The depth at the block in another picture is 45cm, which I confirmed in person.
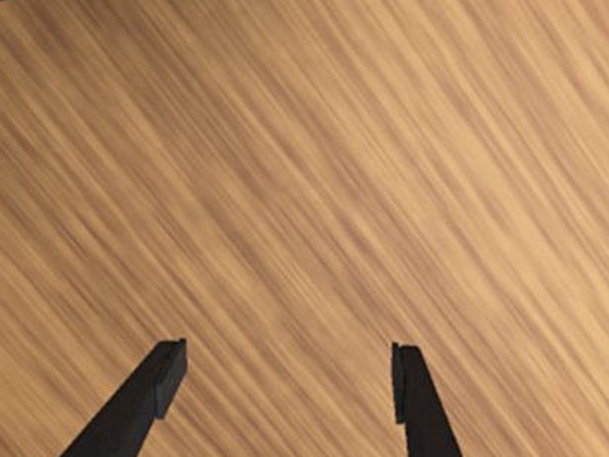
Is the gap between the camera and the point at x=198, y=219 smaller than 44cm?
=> yes
